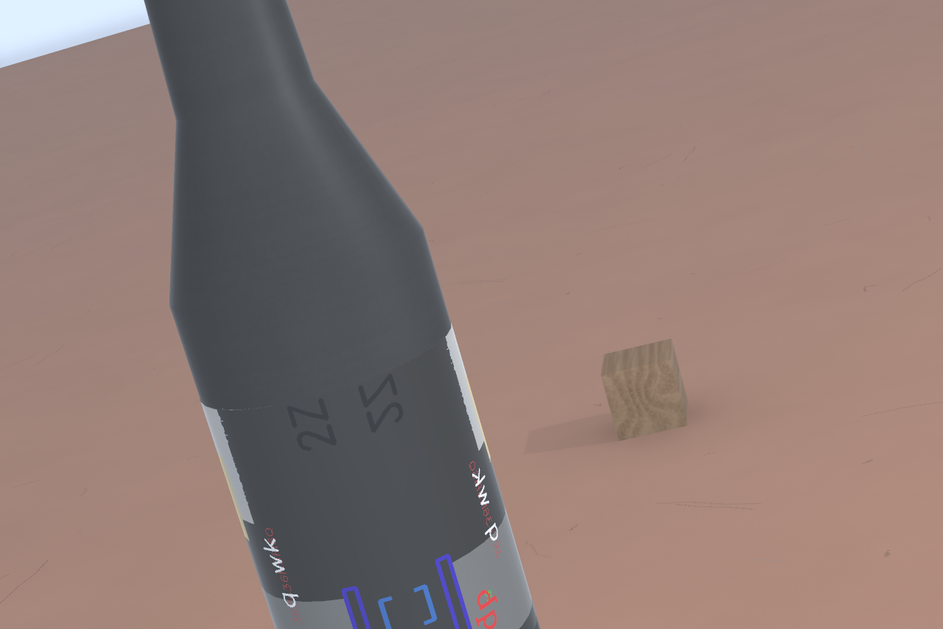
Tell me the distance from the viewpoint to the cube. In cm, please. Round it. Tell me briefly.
I'd say 69 centimeters.
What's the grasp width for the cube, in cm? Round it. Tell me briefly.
About 3 centimeters.
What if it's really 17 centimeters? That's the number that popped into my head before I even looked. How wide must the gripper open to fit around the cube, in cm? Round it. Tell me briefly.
Probably around 3 centimeters.
